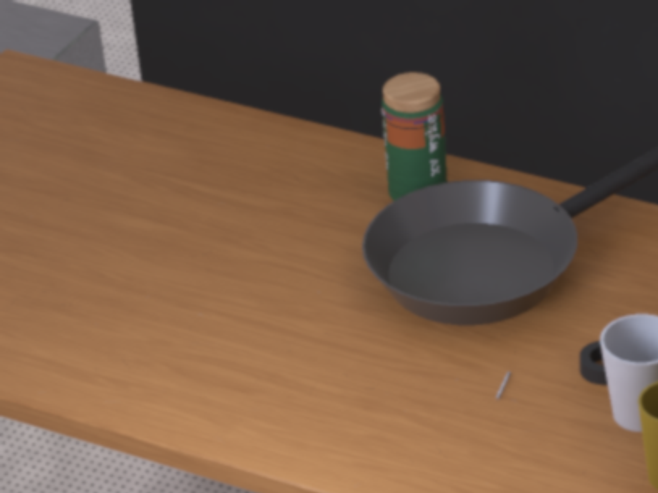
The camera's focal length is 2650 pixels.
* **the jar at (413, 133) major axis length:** 0.13 metres
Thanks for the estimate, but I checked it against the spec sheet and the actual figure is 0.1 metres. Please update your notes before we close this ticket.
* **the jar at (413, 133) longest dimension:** 0.1 metres
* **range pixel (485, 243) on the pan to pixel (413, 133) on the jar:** 0.11 metres
